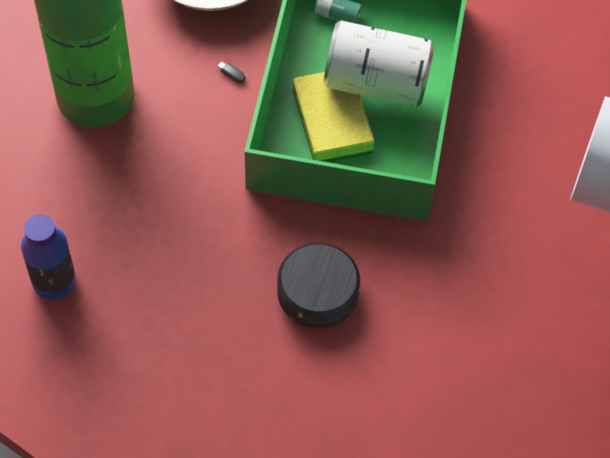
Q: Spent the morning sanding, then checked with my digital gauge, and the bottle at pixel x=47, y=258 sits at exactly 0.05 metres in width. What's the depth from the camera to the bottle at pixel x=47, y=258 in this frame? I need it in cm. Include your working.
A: Actual size = 5.0 cm (given)
Opposite edges: (25, 262), (69, 251)
Size in pixels = √((69 - 25)² + (262 - 251)²) = 45 px
Focal length ≈ 1420 px
Distance from the camera = focal length · actual size / size in pixels = 1420 · 5.0 / 45 = 157.8 cm
